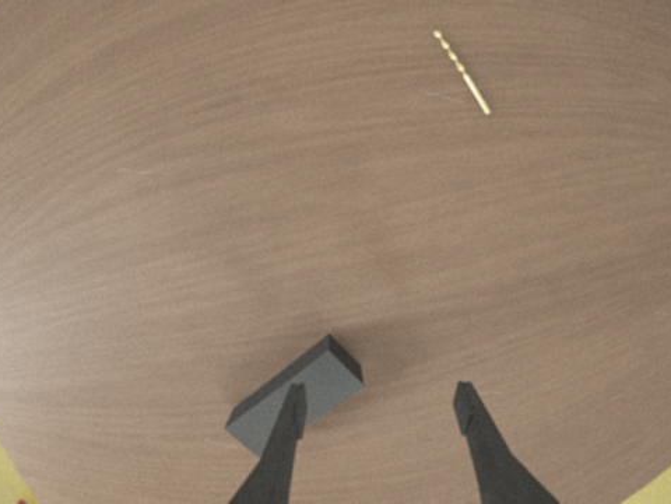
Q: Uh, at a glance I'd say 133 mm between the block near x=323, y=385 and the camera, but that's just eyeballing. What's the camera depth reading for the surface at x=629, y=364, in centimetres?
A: 18.8 centimetres
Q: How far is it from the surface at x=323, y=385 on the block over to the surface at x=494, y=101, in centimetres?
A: 18.2 centimetres
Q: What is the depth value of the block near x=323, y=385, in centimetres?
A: 16.3 centimetres
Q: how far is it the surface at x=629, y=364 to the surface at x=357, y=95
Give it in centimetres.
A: 28.9 centimetres
